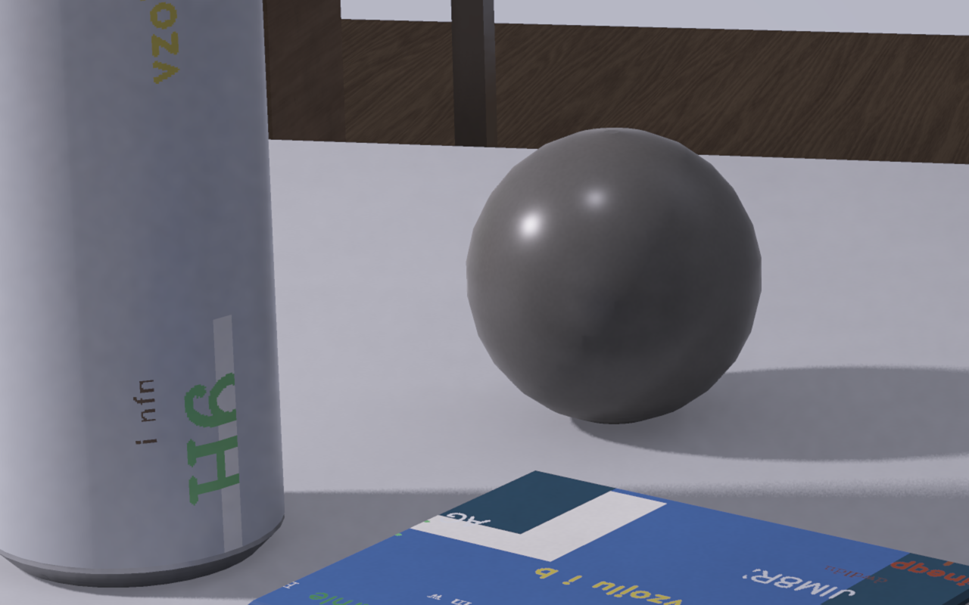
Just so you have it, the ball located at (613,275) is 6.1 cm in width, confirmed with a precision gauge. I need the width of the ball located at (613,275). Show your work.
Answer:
Physical size ≈ 6.1 cm (your figure)
Answer: 6.1 cm
